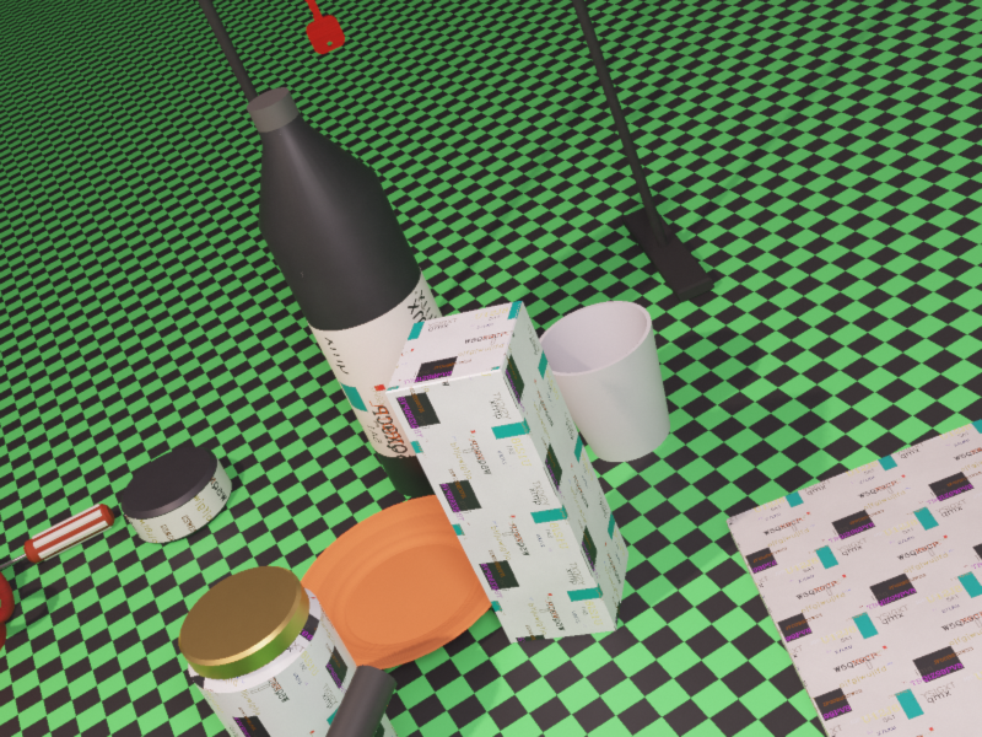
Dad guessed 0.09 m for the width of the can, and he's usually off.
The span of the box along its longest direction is 0.213 m.
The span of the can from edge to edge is 0.083 m.
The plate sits 0.972 m from the camera.
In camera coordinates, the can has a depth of 1.111 m.
